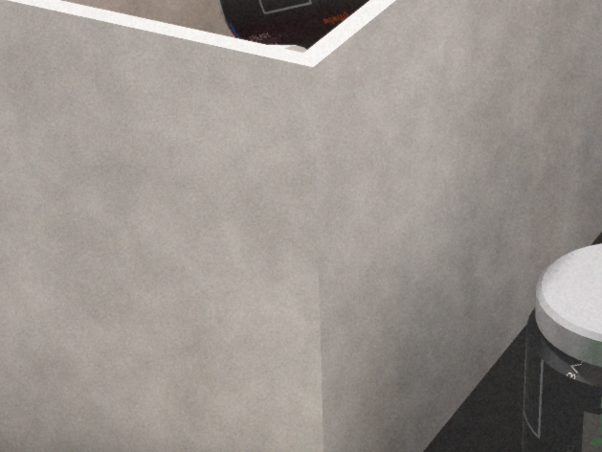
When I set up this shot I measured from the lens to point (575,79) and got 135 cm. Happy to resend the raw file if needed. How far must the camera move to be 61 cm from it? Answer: 74 cm.
